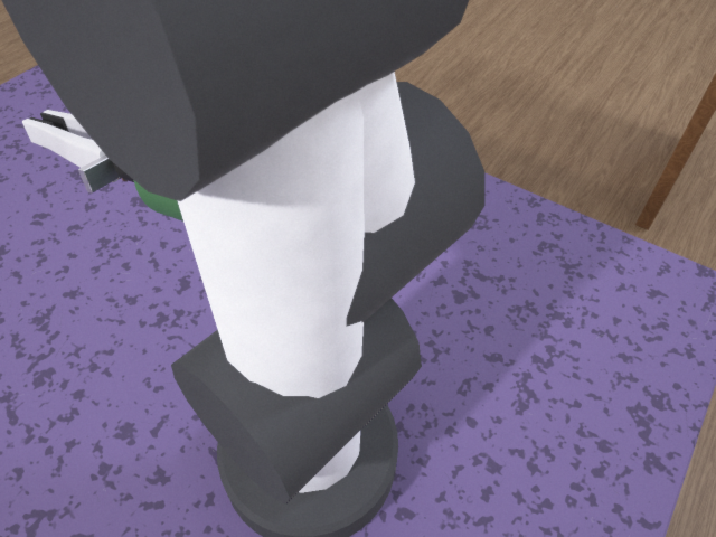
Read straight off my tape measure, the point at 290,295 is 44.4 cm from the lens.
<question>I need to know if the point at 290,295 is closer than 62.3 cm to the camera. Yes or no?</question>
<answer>Yes</answer>
